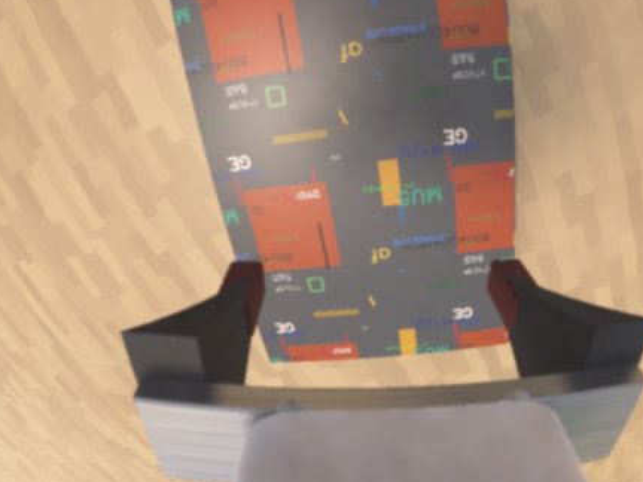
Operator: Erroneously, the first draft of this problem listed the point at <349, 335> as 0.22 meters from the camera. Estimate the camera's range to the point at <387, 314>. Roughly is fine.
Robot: About 0.2 meters
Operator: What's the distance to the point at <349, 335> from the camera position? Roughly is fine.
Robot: About 0.21 meters
